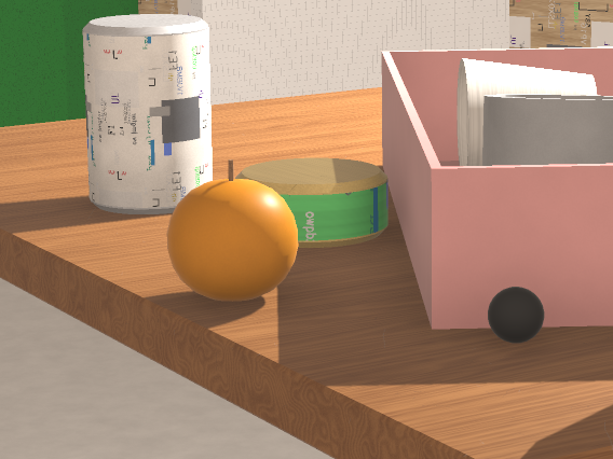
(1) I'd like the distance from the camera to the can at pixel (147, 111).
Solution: About 1157 millimetres
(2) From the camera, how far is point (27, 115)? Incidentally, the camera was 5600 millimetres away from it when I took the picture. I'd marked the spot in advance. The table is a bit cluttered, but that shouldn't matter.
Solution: 5600 millimetres
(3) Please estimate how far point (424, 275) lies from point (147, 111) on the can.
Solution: About 264 millimetres
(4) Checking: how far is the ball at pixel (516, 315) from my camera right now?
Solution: About 887 millimetres
